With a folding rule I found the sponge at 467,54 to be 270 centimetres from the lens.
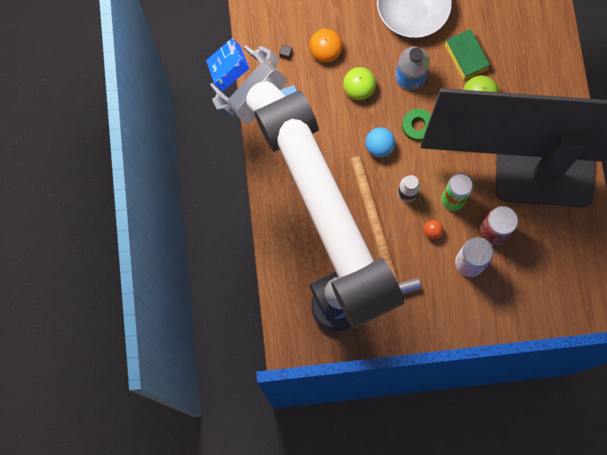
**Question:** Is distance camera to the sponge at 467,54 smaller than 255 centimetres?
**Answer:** no

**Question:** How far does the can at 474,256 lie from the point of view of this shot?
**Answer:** 249 centimetres

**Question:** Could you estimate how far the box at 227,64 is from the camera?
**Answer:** 235 centimetres

